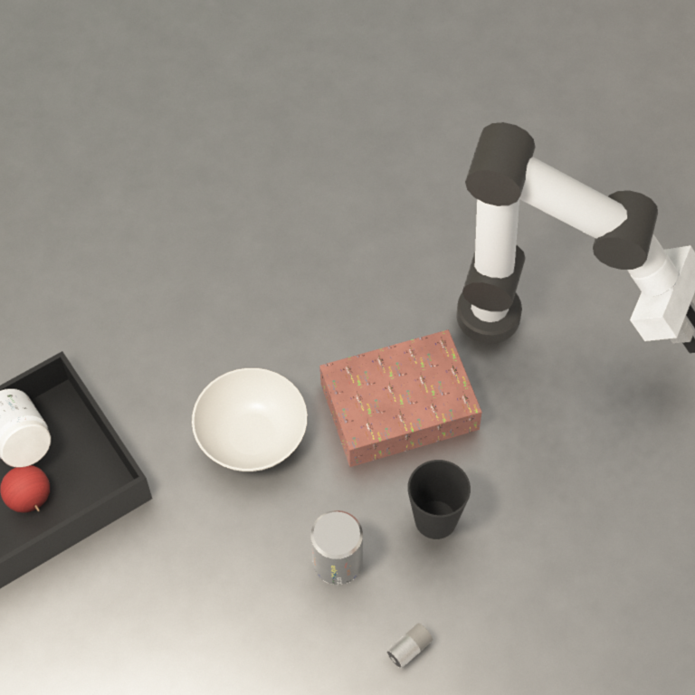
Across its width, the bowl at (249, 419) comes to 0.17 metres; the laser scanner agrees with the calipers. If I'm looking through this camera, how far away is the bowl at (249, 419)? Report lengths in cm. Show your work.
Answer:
True span = 17.0 cm, as given
Edge pixels: (192, 419), (306, 419)
Span in pixels = 306 - 192 = 114 px
Focal length ≈ 1510 px
Depth = focal length × true span / span in pixels = 1510 × 17.0 / 114 = 225.2 cm
